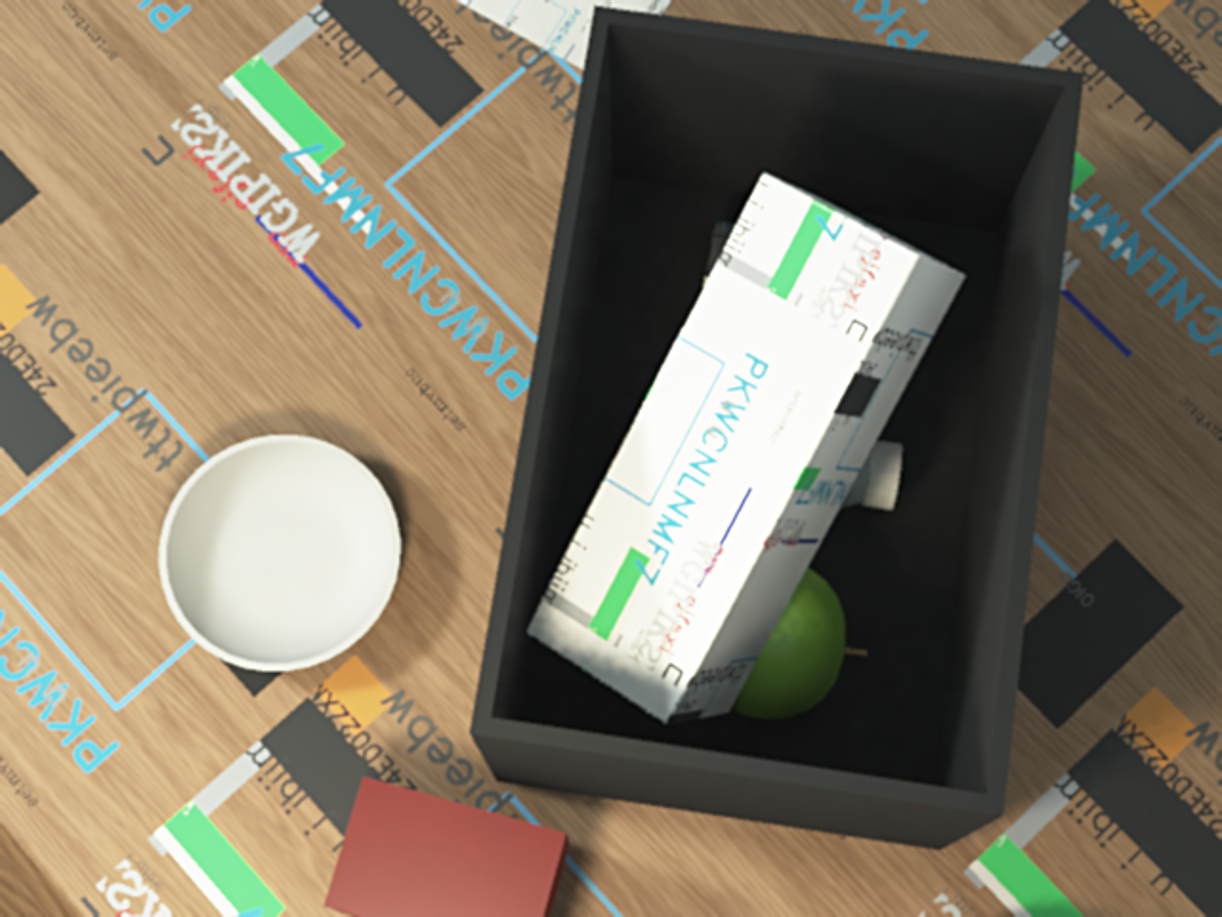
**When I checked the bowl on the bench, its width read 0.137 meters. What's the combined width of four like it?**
0.548 meters.

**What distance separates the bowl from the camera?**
1.272 meters.

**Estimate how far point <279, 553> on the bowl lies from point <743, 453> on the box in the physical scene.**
0.33 meters.

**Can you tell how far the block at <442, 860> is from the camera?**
1.157 meters.

